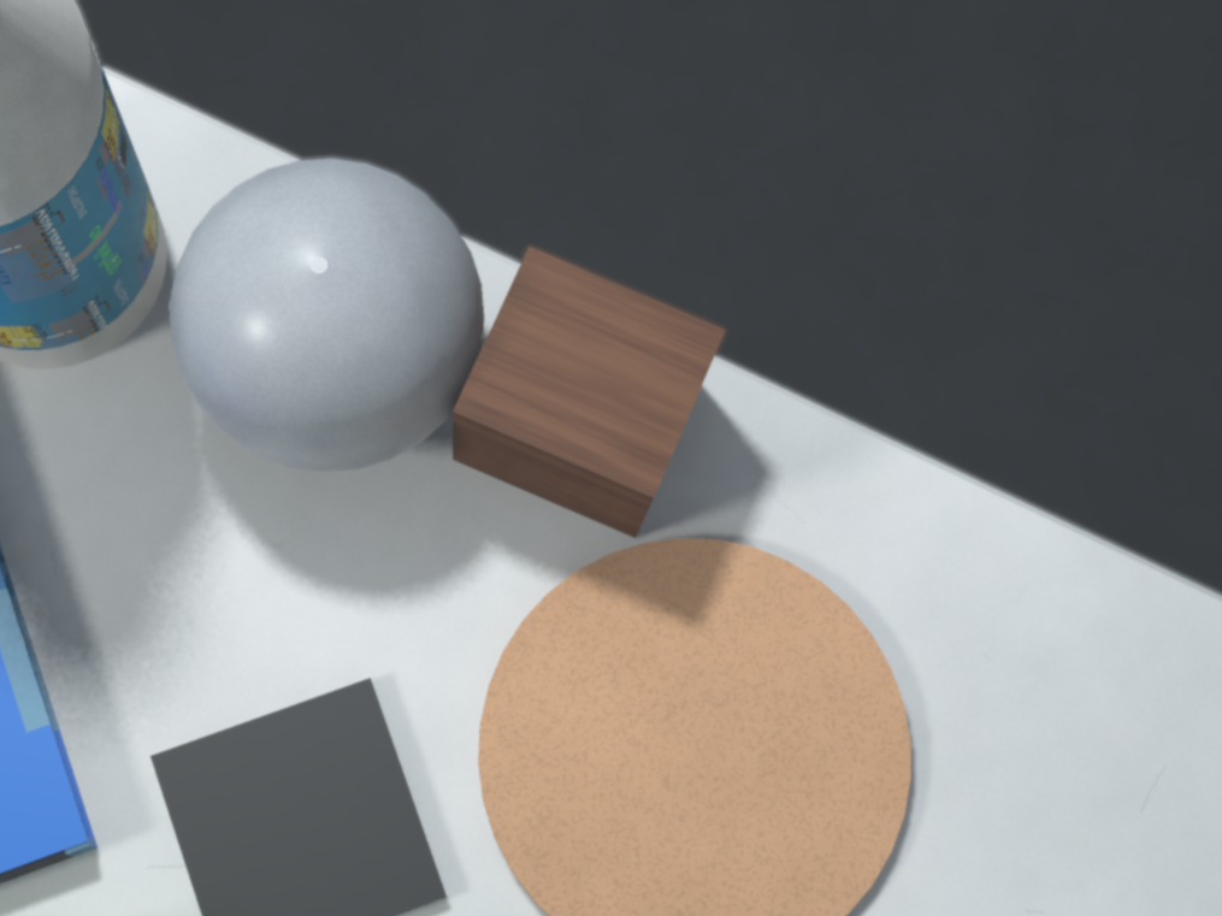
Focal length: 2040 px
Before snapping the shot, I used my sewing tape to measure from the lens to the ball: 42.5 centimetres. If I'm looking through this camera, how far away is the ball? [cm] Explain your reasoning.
Distance from the camera ≈ 42.5 cm (your figure)
No estimate is needed, so the answer is 42.5 cm.
